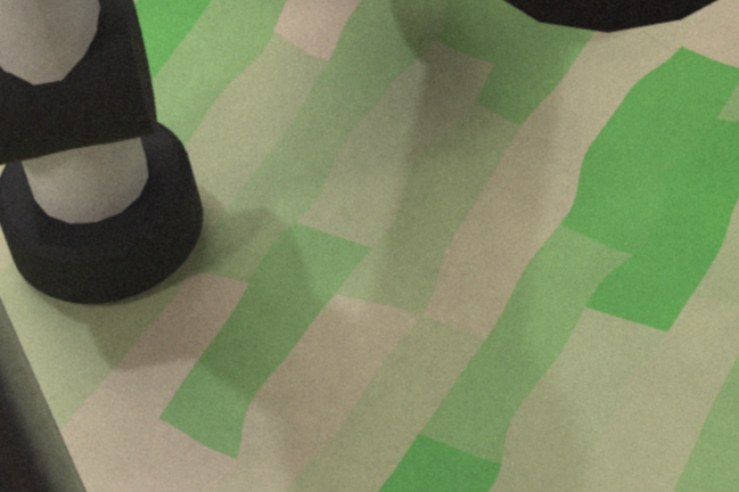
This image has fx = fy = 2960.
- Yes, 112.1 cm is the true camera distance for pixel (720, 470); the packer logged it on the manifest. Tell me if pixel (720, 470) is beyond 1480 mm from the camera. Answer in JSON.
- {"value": false}
